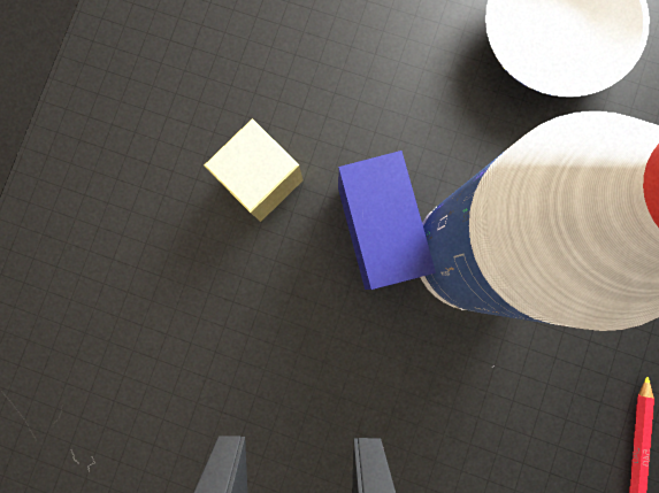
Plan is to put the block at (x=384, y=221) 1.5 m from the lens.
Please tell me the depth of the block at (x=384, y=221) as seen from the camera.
It's 0.227 m away.
